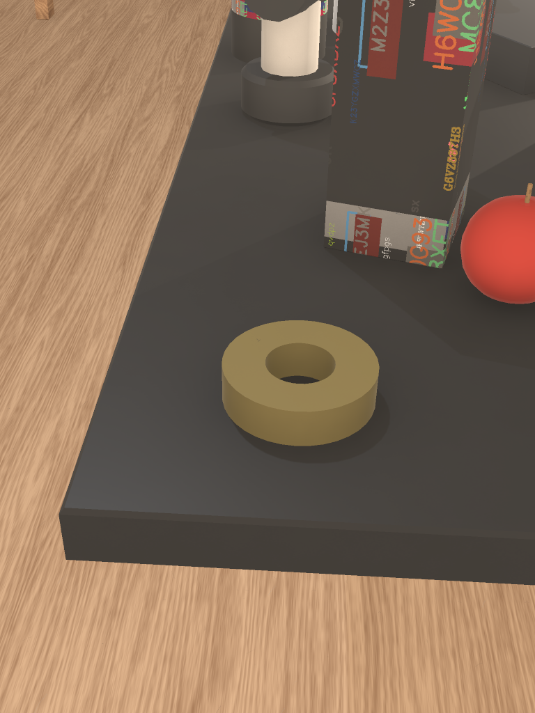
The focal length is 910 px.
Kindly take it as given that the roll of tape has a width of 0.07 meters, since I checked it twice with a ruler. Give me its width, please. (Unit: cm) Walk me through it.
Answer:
True span = 7.0 cm (given)
There's nothing to calculate: the width is 7.0 cm.
